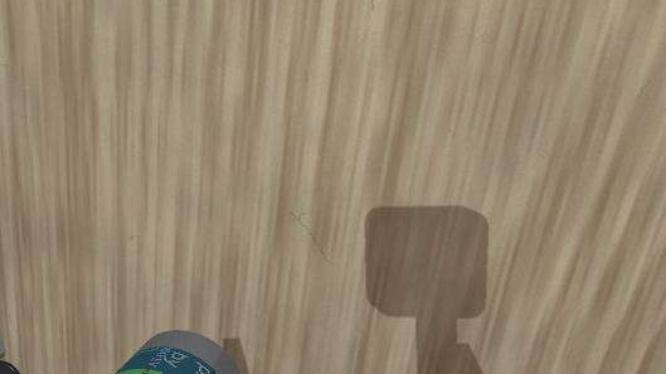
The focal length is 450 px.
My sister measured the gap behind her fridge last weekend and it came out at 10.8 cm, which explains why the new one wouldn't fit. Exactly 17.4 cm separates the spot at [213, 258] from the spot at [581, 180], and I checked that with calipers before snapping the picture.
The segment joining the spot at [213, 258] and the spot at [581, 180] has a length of 17.4 cm.
